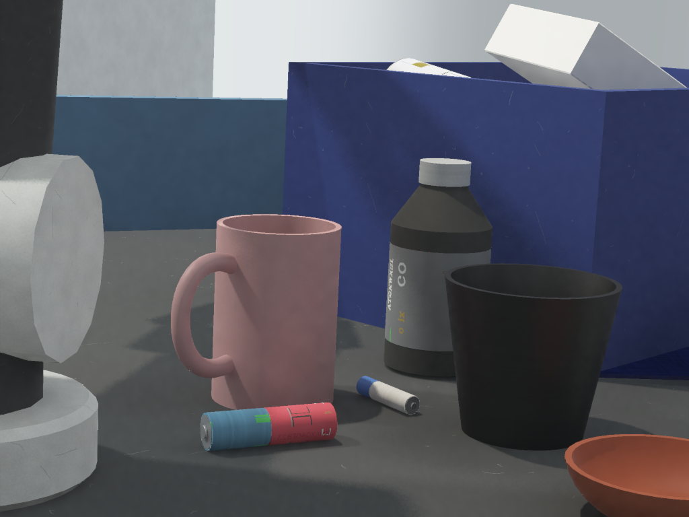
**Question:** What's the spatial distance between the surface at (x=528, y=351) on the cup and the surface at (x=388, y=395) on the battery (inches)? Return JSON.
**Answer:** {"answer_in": 4.1}

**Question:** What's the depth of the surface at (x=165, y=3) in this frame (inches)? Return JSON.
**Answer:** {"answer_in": 222.4}

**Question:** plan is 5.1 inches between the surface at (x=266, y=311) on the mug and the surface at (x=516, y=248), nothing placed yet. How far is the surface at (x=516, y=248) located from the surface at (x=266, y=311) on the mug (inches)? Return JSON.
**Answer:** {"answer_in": 7.8}

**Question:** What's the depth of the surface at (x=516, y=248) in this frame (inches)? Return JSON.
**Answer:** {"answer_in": 33.9}

